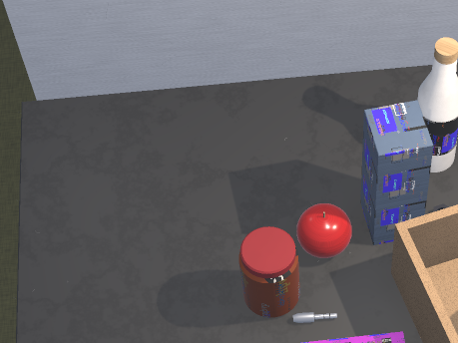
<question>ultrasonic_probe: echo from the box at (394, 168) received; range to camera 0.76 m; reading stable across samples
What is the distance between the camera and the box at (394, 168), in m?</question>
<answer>0.76</answer>
